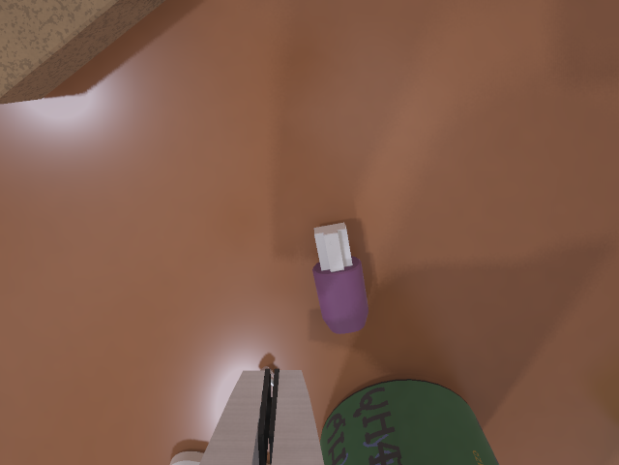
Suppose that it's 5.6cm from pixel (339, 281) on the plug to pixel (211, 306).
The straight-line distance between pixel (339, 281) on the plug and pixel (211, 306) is 5.6cm.
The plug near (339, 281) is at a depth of 14.8cm.
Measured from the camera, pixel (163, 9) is 12.7cm away.
